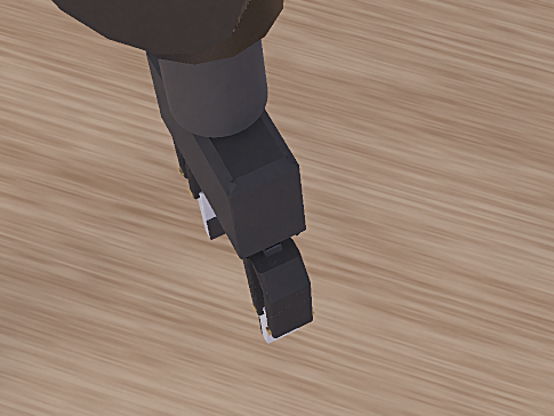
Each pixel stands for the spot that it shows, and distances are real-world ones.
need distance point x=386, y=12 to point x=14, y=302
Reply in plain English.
I'd say 43.2 centimeters.
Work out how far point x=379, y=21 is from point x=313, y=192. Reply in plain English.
19.5 centimeters or so.
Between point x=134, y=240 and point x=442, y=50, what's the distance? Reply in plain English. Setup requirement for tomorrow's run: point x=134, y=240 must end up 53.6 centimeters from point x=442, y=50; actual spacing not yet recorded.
Looks like 33.1 centimeters.
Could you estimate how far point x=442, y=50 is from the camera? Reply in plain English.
About 133.5 centimeters.
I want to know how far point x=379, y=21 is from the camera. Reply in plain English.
Somewhere near 135.2 centimeters.
